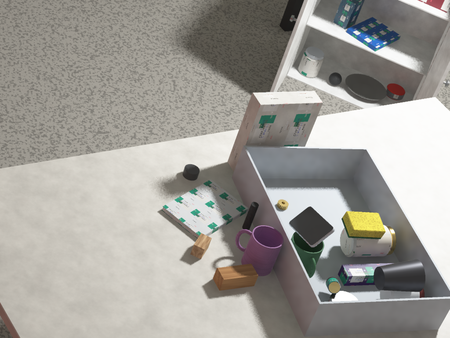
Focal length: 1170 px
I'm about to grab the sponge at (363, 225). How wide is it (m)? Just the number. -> 0.07
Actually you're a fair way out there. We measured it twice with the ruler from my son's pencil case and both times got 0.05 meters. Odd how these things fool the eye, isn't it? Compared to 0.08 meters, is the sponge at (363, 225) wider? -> no
